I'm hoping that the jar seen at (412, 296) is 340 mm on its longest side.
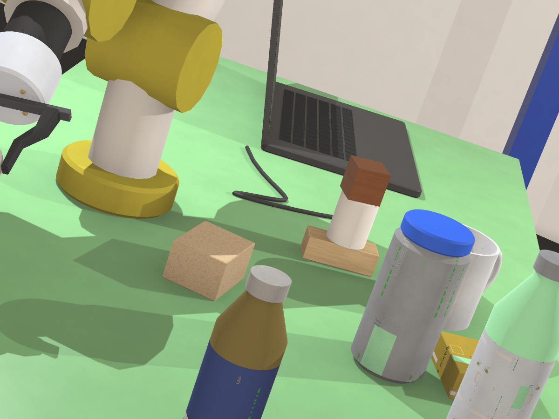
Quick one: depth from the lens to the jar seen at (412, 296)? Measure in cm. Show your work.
Physical span ~ 15.7 cm
Opposite edges: (379, 378), (444, 215)
Apparent span = sqrt((444 - 379)**2 + (378 - 215)**2) = 175 px
Focal length ~ 1170 px
Distance from the camera = focal length * physical span / apparent span = 1170 * 15.7 / 175 = 105.0 cm
